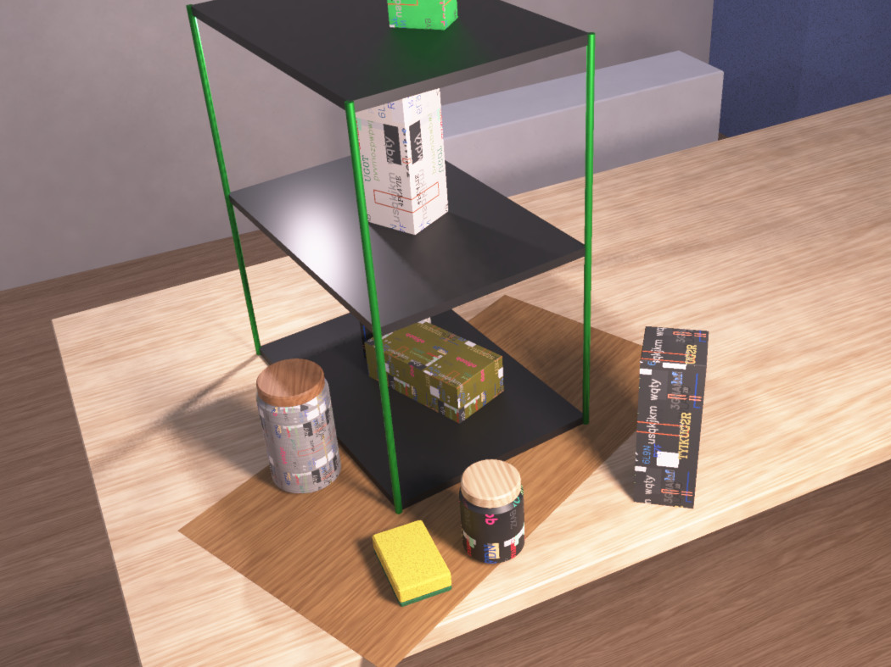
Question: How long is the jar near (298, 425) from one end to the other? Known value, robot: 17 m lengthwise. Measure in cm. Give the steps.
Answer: 17 m can't be right, so I'll go by the picture.
Distance from the camera ≈ 121.9 cm
Endpoints: (285, 359), (312, 491)
Size in pixels = √((312 - 285)² + (491 - 359)²) = 135 px
Focal length ≈ 1040 px
Real size = distance from the camera × size in pixels / focal length = 121.9 × 135 / 1040 = 15.8 cm
